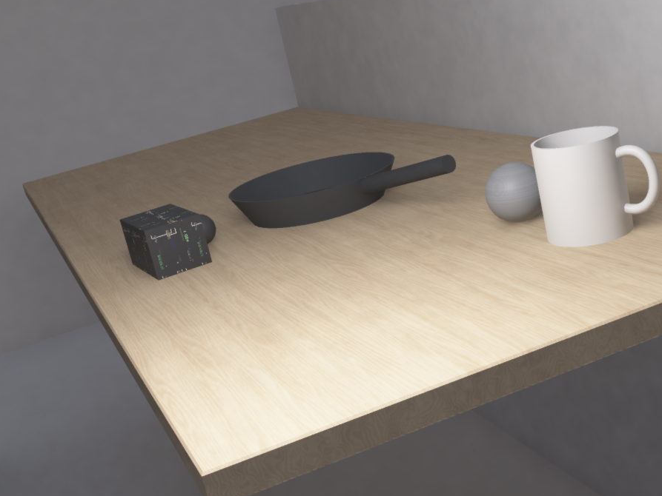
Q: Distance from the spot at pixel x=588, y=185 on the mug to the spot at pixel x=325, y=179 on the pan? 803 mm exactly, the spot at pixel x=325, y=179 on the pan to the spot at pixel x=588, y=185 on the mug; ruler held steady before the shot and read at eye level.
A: 803 mm
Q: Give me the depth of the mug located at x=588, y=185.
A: 1292 mm
